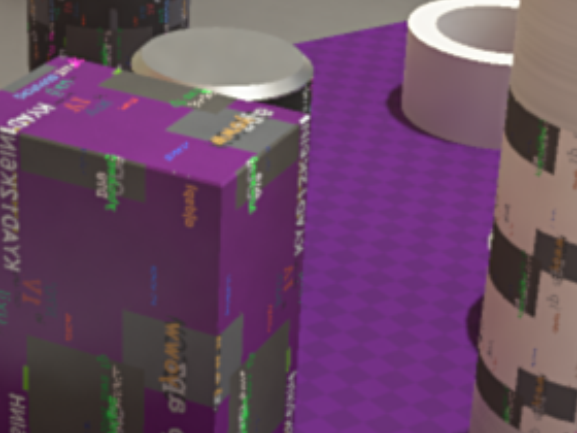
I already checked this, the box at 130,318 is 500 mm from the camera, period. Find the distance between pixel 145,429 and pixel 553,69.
161 mm
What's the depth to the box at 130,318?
500 mm
